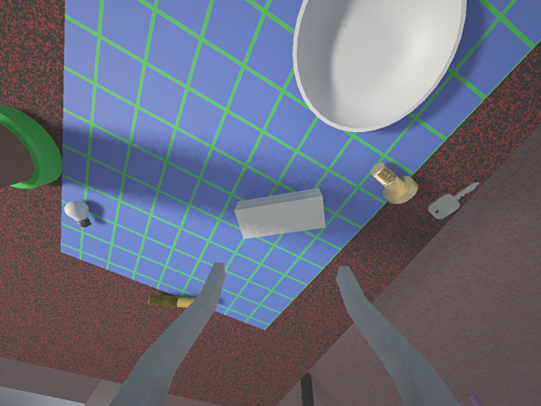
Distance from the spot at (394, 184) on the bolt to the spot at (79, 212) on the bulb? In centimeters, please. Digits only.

37.2

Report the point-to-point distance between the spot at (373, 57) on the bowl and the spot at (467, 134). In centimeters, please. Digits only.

12.6

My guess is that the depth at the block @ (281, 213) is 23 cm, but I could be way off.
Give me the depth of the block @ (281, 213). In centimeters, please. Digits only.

21.6

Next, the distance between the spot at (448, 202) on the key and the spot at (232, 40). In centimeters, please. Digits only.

28.5

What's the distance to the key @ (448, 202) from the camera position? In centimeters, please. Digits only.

22.1

